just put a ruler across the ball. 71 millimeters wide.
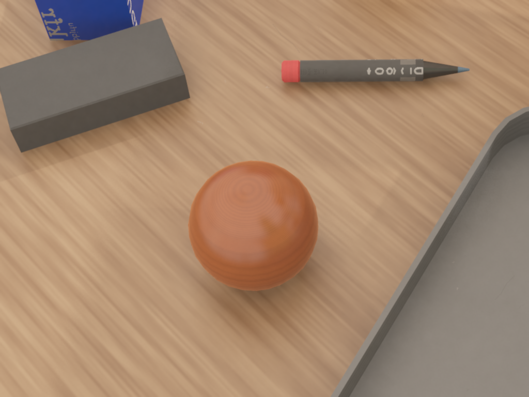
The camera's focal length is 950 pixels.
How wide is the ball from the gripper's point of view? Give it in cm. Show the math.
Actual size = 7.1 cm (given)
No estimate is needed, so the answer is 7.1 cm.
